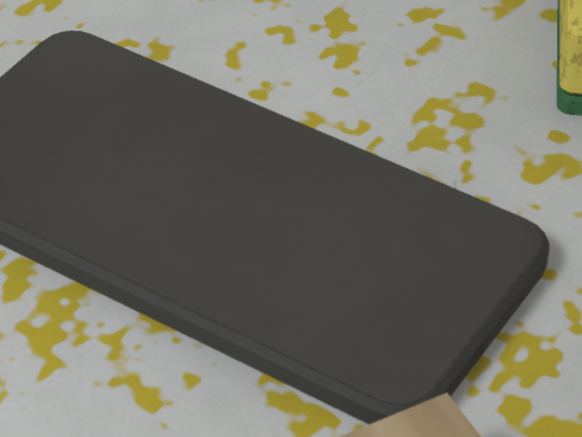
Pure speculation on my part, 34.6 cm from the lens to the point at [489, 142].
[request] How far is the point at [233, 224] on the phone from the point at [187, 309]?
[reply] approximately 2.8 cm
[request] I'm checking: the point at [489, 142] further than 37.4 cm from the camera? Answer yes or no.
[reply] yes
